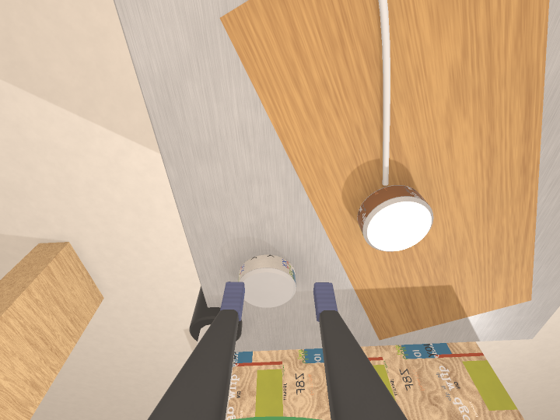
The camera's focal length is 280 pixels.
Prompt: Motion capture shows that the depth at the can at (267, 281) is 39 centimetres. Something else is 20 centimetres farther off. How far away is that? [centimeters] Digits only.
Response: 59

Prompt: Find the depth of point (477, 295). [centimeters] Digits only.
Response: 47

